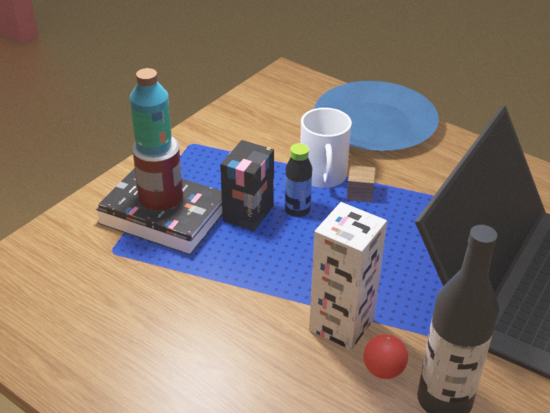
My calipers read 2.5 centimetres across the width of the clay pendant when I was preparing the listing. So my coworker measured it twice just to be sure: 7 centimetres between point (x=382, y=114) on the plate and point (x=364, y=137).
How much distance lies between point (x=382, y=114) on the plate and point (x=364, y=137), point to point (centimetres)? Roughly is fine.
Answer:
7
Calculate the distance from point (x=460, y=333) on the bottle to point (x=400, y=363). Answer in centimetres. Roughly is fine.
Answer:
12
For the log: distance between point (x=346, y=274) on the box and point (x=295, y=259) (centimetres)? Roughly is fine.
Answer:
18
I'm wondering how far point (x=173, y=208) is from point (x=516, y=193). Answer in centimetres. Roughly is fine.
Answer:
42
